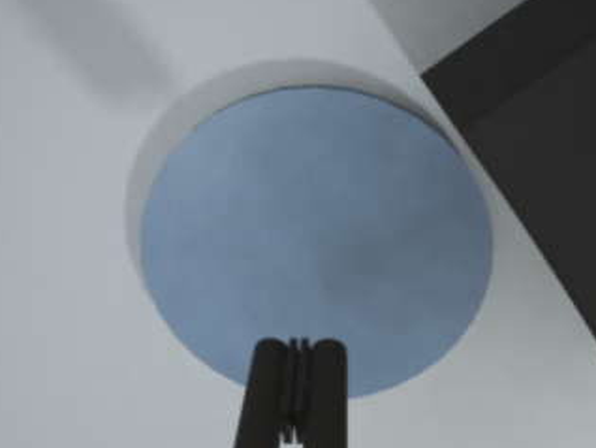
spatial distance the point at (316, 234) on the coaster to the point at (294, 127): 27 millimeters
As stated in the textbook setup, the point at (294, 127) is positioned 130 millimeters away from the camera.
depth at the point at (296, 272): 147 millimeters
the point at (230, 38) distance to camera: 126 millimeters
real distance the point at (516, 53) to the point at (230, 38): 66 millimeters
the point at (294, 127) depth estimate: 130 millimeters
